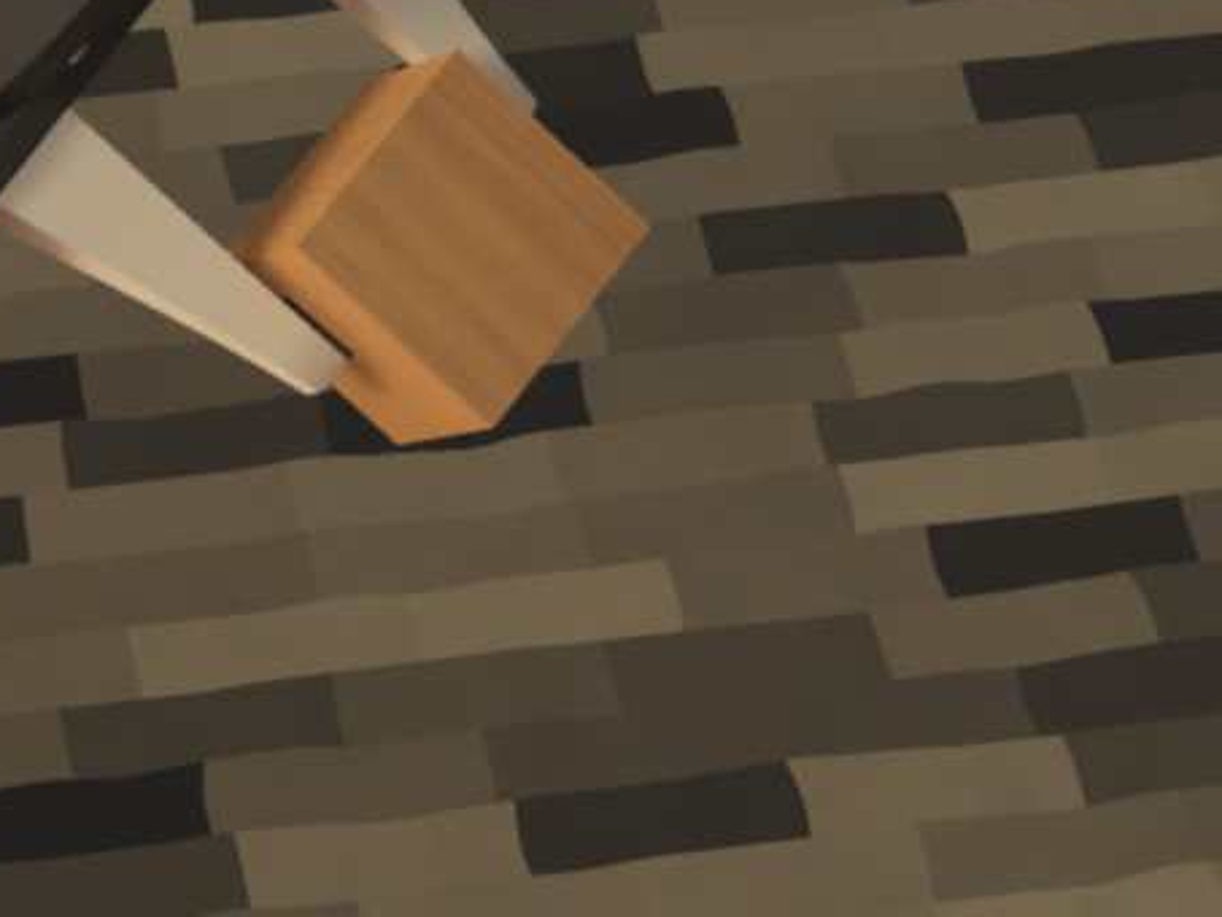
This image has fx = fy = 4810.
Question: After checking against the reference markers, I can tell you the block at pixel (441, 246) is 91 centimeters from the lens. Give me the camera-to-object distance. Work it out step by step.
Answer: Distance from the camera = 91.0 cm (as stated)
There's nothing to calculate: the depth is 91.0 cm.
